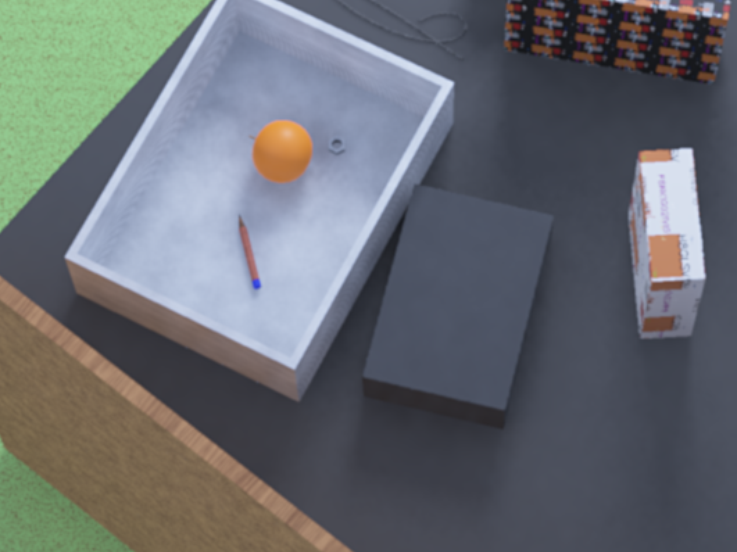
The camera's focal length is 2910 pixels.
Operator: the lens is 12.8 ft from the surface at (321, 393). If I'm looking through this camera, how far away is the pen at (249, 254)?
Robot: 13 ft
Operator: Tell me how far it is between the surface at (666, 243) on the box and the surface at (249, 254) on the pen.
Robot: 1.9 ft
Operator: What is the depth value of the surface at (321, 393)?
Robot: 12.8 ft
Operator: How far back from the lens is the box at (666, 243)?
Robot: 12.2 ft
